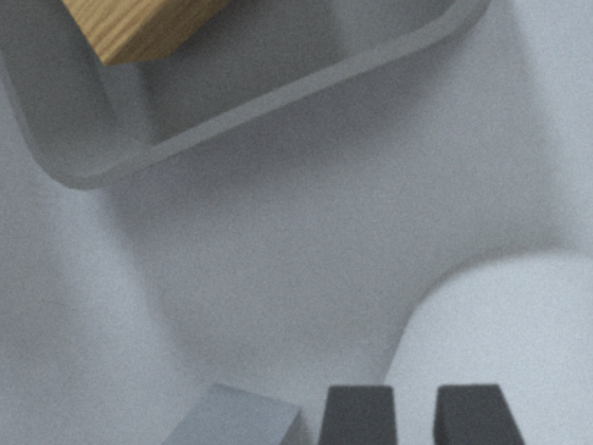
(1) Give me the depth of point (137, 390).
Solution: 0.266 meters.
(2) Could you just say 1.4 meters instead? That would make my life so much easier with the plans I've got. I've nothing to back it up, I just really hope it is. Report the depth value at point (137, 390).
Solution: 0.266 meters.
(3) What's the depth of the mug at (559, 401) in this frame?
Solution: 0.104 meters.
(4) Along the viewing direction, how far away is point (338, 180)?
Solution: 0.202 meters.
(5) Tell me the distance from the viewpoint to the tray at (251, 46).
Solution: 0.194 meters.
